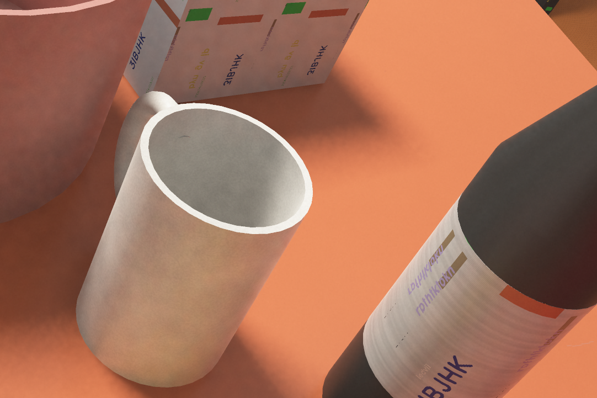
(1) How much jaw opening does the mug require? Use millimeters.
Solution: 65 millimeters
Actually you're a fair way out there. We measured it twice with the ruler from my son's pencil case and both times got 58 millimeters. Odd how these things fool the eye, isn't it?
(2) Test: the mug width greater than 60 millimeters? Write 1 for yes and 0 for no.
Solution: 0
